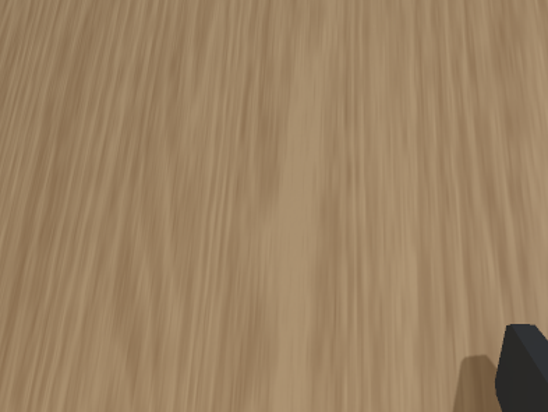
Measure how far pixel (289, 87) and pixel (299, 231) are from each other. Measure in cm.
Around 4 centimetres.
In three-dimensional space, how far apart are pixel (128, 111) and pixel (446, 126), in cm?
Around 9 centimetres.
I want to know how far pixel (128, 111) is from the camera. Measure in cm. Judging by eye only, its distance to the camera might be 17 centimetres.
Around 18 centimetres.
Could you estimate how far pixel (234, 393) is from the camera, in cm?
Around 14 centimetres.
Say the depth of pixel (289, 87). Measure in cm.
Around 16 centimetres.
